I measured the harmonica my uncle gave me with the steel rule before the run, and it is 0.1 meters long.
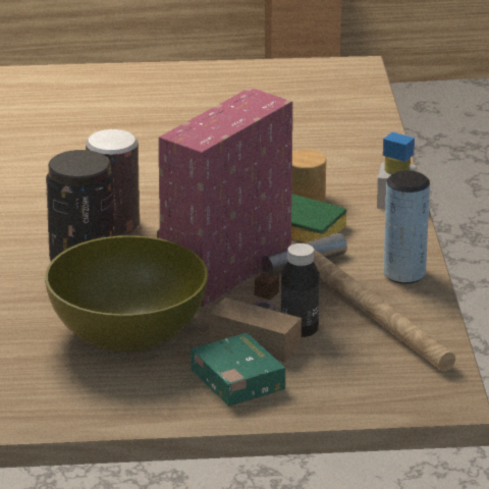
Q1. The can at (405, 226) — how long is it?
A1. approximately 0.14 meters

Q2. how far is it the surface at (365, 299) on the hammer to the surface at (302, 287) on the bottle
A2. approximately 0.1 meters

